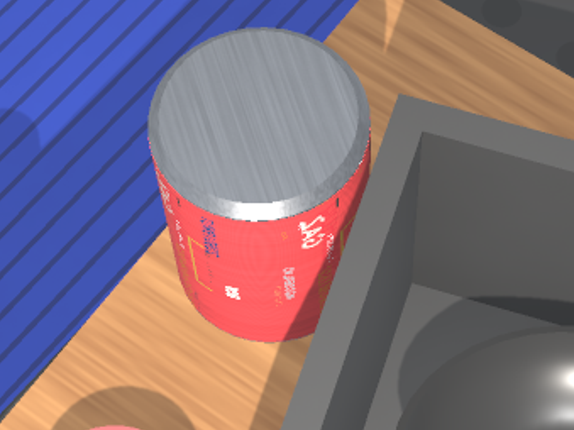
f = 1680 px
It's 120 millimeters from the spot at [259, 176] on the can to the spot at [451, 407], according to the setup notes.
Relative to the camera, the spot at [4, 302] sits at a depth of 1538 millimeters.
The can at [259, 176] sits 598 millimeters from the camera.
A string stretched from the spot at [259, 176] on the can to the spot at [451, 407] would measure 120 millimeters.
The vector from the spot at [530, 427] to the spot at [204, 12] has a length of 1079 millimeters.
